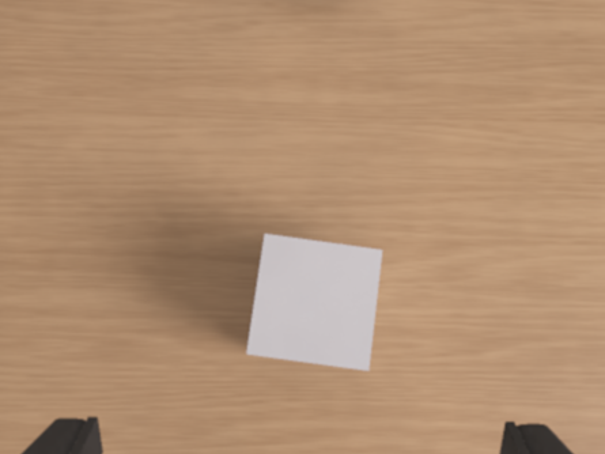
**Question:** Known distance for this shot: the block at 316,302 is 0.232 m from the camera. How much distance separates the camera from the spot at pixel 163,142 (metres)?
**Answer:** 0.292

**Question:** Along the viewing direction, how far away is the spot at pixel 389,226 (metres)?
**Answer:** 0.287

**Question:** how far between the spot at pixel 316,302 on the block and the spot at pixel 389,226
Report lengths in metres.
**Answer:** 0.072

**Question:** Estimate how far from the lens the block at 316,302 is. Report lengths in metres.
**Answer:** 0.232

